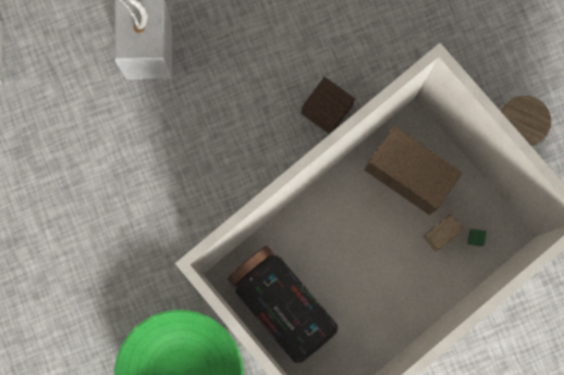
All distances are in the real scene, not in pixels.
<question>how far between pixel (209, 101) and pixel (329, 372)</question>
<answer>Between pixel (209, 101) and pixel (329, 372), the distance is 38 centimetres.</answer>
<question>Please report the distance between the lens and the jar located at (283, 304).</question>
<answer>The camera is separated from the jar located at (283, 304) by 133 centimetres.</answer>
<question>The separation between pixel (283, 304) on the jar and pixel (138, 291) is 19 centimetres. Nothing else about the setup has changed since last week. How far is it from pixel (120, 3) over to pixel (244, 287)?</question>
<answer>A string stretched from pixel (120, 3) to pixel (244, 287) would measure 36 centimetres.</answer>
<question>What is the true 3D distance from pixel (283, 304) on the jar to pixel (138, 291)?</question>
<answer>Between pixel (283, 304) on the jar and pixel (138, 291), the distance is 19 centimetres.</answer>
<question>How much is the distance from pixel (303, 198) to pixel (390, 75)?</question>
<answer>From pixel (303, 198) to pixel (390, 75) it is 19 centimetres.</answer>
